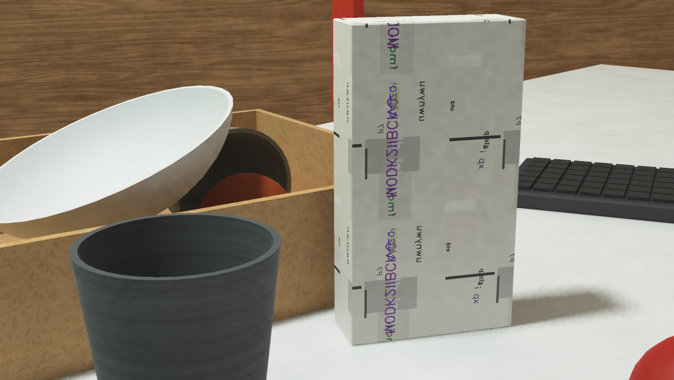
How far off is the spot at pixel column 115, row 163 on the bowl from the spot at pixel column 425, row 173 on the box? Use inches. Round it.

approximately 10in

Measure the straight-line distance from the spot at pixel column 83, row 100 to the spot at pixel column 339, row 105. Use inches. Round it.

approximately 118in

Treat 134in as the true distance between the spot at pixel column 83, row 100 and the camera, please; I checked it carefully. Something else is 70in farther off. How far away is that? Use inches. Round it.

204in

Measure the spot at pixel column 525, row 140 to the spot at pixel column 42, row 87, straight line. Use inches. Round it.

approximately 106in

